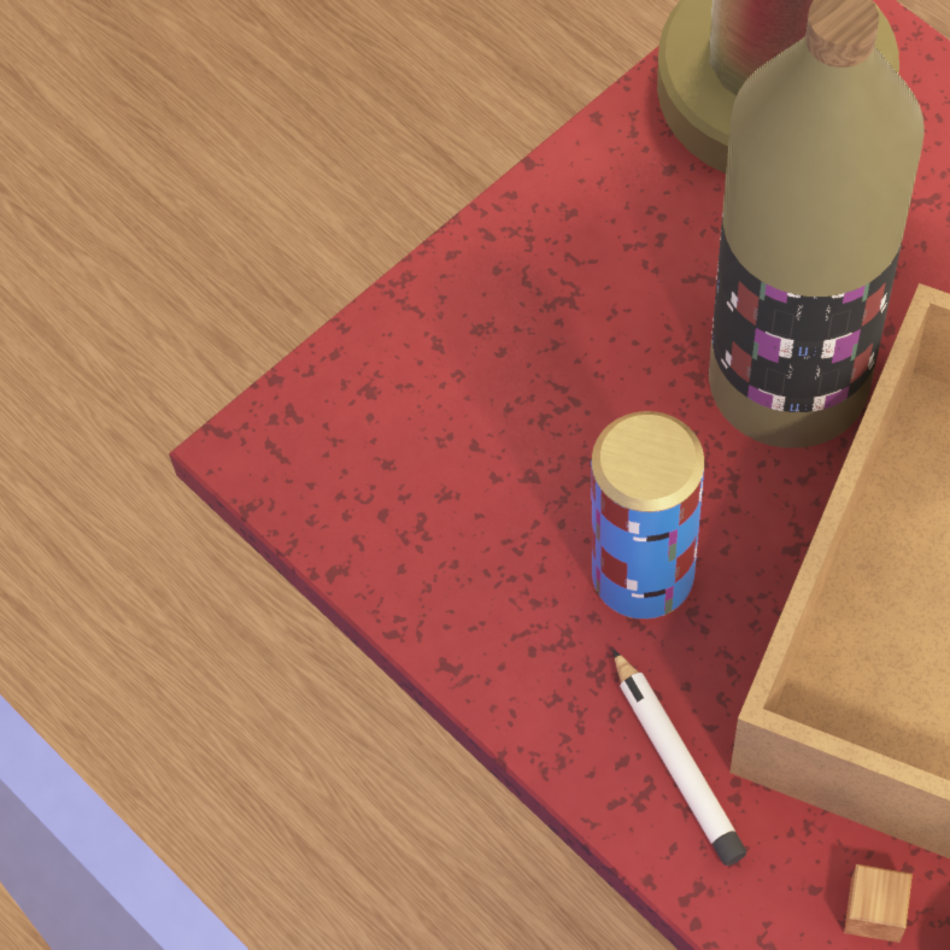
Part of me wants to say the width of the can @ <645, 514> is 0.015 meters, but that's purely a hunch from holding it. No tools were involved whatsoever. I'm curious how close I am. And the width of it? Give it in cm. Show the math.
Distance from the camera ≈ 111.0 cm
Endpoints: (592, 515), (699, 515)
Size in pixels = 699 - 592 = 107 px
Focal length ≈ 2330 px
True size = distance from the camera · size in pixels / focal length = 111.0 · 107 / 2330 = 5.1 cm
